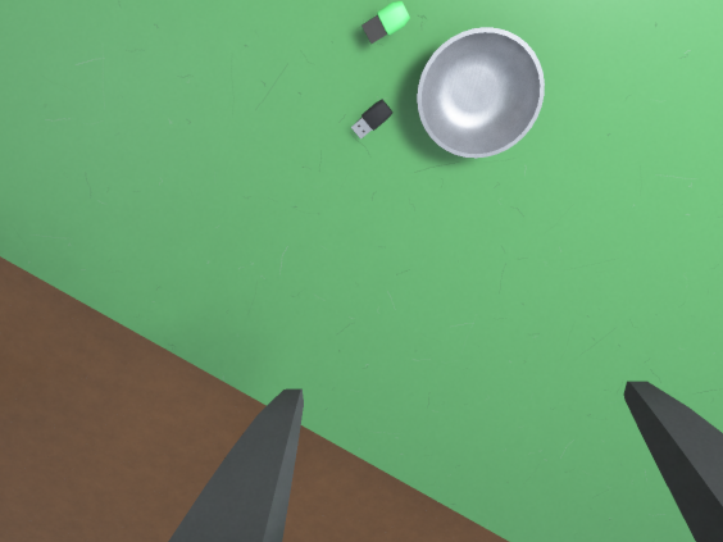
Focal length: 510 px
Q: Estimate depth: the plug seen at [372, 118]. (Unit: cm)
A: 38.3 centimetres
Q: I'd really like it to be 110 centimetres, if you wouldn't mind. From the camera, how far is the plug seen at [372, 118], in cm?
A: 38.3 centimetres
